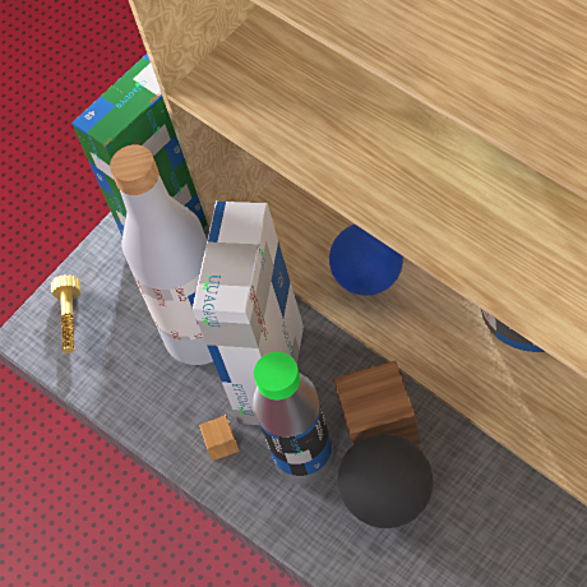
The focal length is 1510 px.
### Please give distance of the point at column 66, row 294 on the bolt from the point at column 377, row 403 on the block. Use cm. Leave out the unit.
28.6

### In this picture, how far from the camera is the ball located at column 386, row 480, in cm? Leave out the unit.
103.6

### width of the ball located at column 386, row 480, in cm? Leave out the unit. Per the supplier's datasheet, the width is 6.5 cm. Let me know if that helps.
6.5

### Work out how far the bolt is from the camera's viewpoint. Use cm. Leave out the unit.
124.6

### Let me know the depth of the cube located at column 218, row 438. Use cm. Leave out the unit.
113.5

